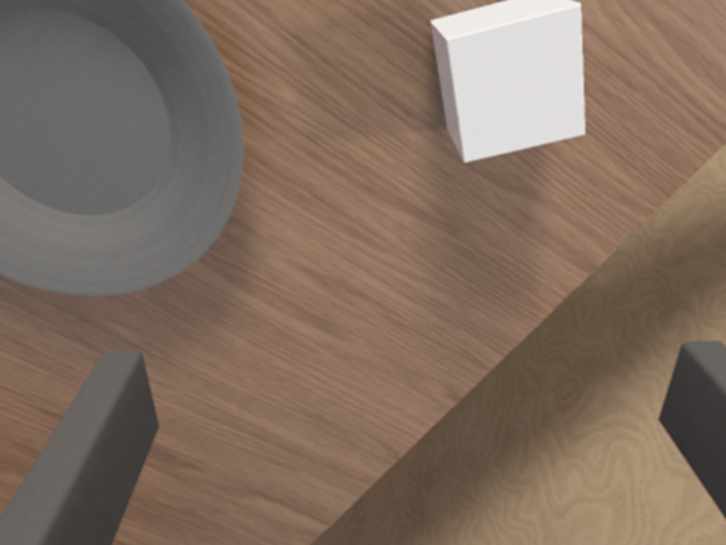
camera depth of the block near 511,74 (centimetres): 21.1
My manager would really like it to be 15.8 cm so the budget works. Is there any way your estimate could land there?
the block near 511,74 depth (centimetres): 21.1
